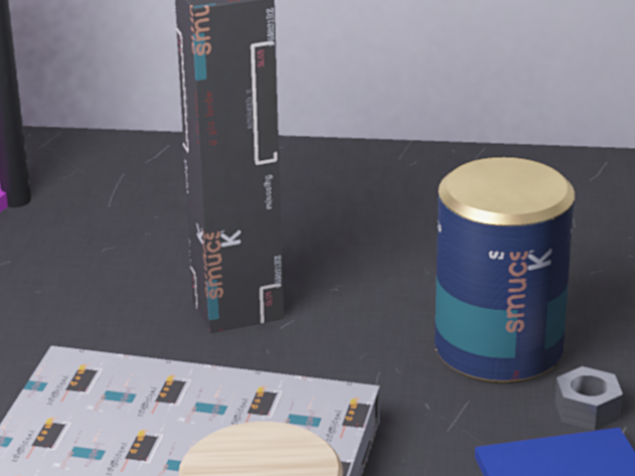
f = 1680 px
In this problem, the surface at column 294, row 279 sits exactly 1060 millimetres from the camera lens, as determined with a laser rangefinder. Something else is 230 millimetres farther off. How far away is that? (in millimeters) 1290
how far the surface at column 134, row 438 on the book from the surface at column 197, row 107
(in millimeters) 189
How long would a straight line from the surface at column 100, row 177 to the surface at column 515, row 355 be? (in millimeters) 372
